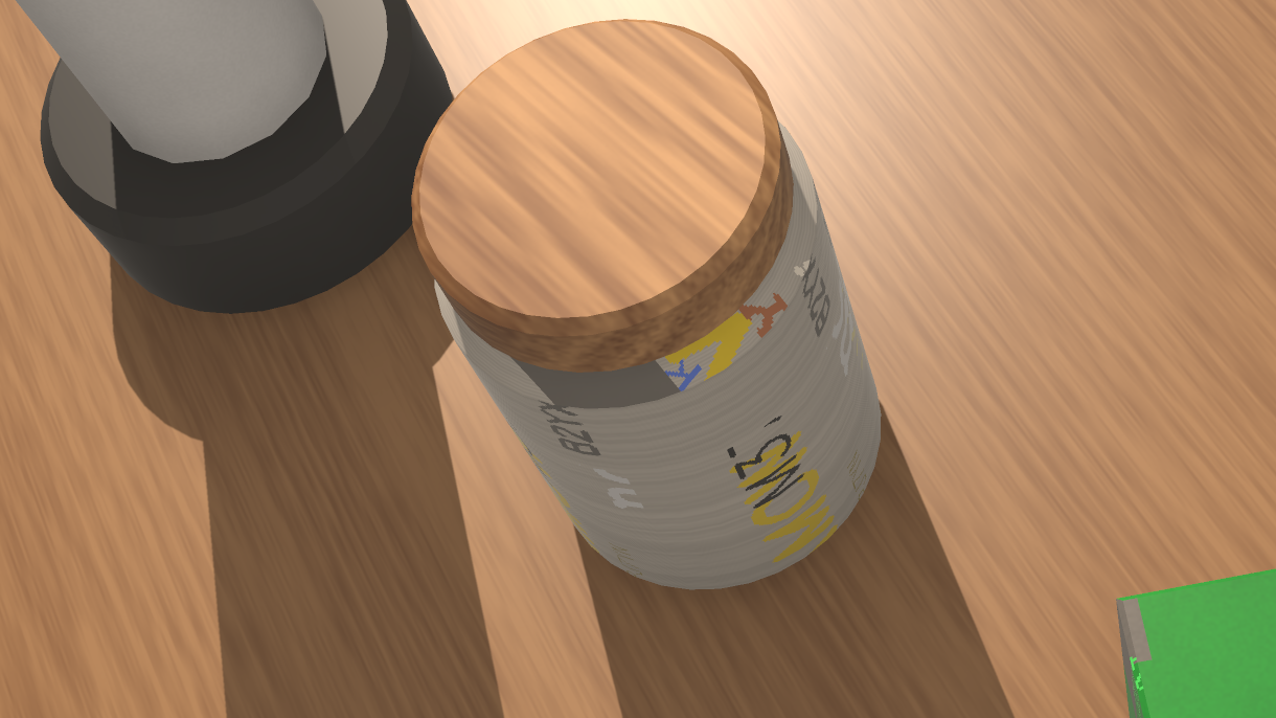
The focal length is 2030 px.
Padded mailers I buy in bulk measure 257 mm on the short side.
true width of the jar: 60 mm
